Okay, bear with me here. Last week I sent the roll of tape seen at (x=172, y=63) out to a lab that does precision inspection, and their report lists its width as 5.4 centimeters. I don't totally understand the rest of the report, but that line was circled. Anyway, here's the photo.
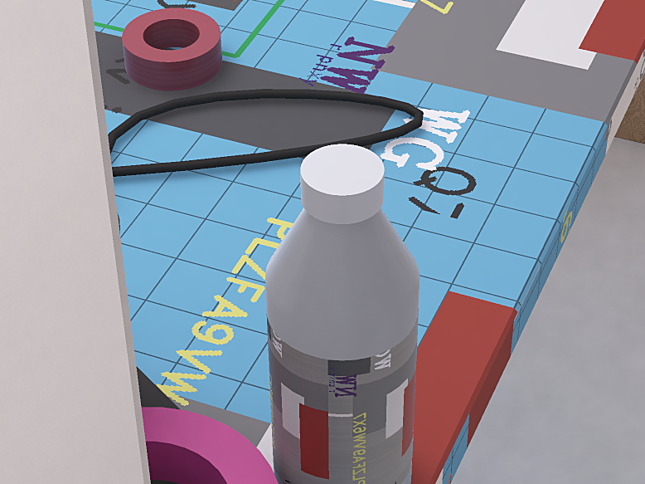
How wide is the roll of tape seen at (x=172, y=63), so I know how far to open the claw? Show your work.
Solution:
True size = 5.4 cm, as given
There's nothing to calculate: the width is 5.4 cm.
